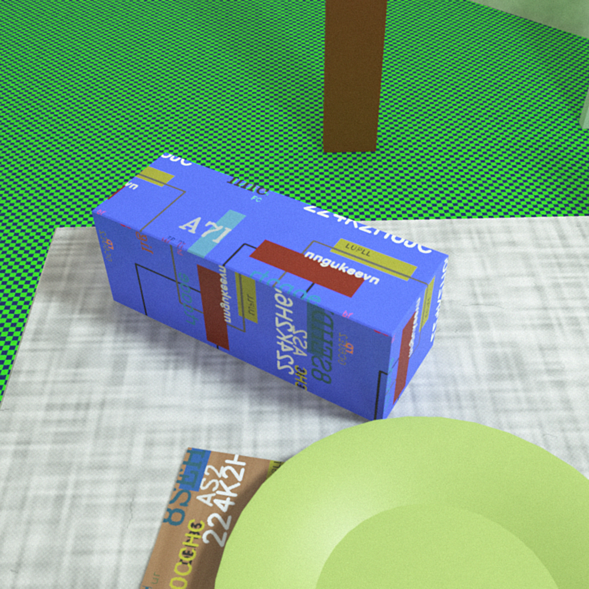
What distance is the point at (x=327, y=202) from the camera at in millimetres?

Approximately 2046 millimetres

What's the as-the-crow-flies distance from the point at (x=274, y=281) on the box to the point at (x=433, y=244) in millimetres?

Approximately 169 millimetres

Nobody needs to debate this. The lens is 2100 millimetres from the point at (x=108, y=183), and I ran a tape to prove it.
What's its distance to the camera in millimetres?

2100 millimetres

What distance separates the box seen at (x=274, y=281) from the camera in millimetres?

Approximately 384 millimetres

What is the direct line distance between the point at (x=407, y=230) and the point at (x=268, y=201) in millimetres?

Approximately 130 millimetres

